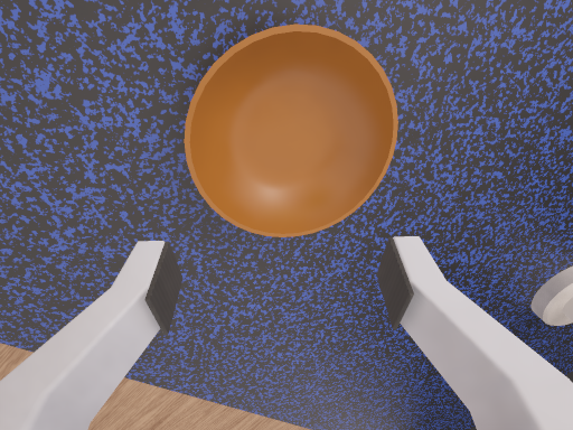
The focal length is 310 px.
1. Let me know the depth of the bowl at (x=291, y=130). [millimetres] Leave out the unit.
210
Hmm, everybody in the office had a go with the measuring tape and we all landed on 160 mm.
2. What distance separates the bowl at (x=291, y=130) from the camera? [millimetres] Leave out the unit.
160
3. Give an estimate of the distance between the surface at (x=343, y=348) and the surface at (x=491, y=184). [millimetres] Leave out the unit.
180
